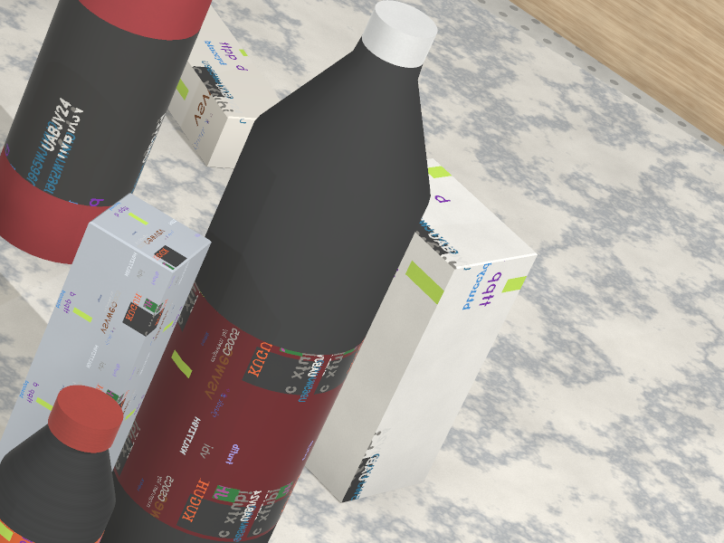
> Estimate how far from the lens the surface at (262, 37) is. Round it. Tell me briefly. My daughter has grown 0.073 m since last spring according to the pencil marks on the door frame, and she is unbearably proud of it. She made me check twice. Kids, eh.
Close to 2 m.
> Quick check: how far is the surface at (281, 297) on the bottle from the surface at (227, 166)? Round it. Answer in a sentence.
That's roughly 0.5 m.
